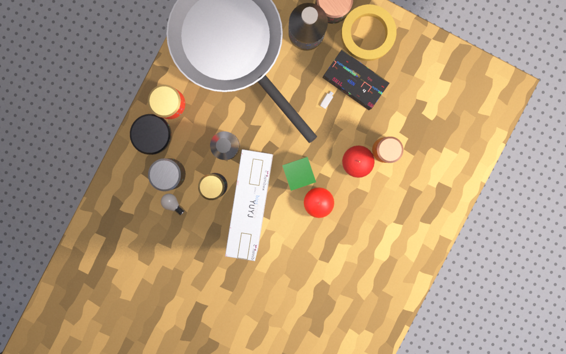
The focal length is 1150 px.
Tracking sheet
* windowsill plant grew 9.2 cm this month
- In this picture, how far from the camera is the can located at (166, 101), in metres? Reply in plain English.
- The can located at (166, 101) has a depth from the camera of 2.31 m.
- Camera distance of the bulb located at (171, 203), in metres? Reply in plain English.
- The range from the camera to the bulb located at (171, 203) is 2.4 m.
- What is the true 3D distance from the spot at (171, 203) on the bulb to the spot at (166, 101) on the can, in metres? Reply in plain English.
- Measured point to point, the spot at (171, 203) on the bulb and the spot at (166, 101) on the can are 0.23 m apart.
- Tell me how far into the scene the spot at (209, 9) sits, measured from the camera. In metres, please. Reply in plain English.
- The spot at (209, 9) has a depth from the camera of 2.43 m.
